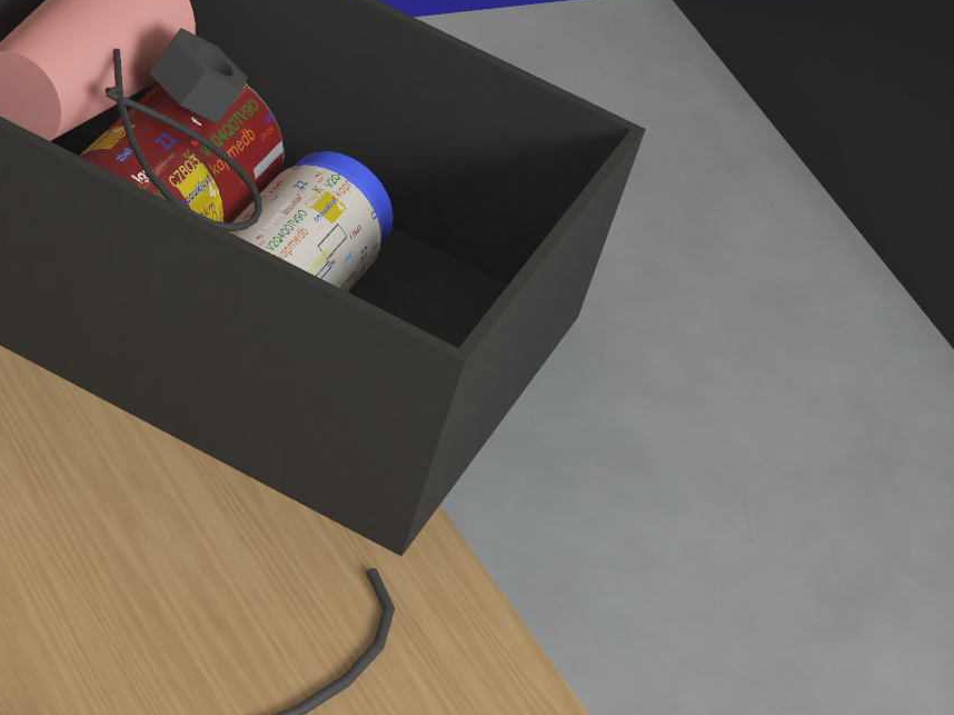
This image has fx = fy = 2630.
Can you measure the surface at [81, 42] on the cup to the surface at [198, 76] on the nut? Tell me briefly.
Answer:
~5.6 cm
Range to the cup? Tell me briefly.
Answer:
119.7 cm, roughly.
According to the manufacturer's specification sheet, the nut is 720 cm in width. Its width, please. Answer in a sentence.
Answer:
It looks closer to 3.9 cm, so I'd double-check that 720 cm.
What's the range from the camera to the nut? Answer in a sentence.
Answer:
It's about 119.3 cm away.
